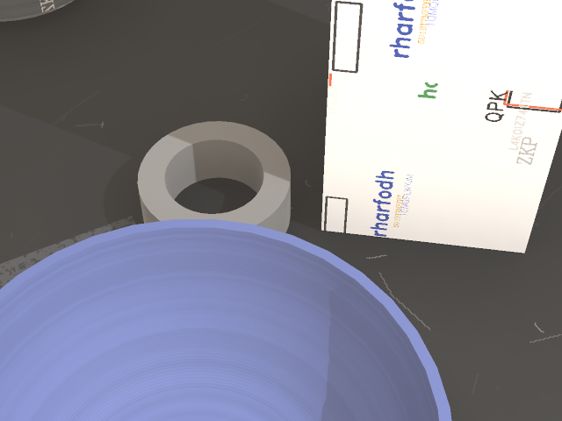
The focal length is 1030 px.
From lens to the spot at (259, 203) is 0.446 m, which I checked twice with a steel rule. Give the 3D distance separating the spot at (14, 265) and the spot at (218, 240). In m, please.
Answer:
Approx. 0.115 m.
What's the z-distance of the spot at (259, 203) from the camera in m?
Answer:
0.446 m.
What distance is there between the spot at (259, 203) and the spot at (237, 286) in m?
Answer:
Approx. 0.055 m.
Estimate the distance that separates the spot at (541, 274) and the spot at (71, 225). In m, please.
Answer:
Approx. 0.213 m.
